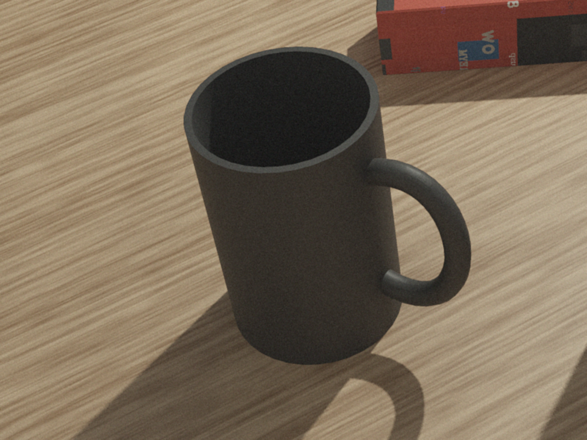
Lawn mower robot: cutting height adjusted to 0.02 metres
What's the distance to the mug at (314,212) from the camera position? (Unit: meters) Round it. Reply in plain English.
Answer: Roughly 0.43 metres from the viewpoint.
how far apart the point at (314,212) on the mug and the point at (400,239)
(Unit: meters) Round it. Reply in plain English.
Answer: About 0.11 metres, straight-line.
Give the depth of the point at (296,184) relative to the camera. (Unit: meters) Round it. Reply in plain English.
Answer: 0.42 metres or so.
